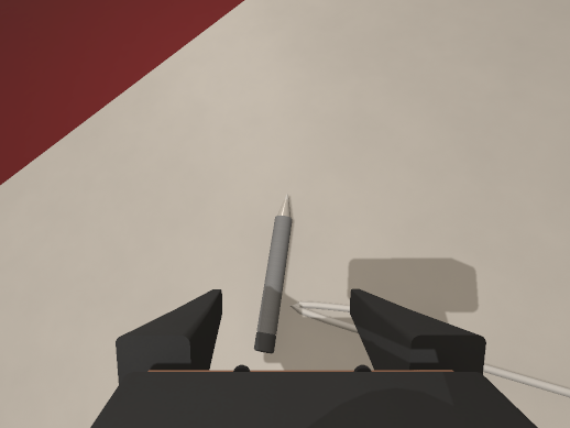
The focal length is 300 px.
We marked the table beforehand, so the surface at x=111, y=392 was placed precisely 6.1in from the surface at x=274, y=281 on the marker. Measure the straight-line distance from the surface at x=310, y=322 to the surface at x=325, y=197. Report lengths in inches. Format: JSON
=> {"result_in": 4.2}
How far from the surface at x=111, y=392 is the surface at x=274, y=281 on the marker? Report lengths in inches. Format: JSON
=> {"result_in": 6.1}
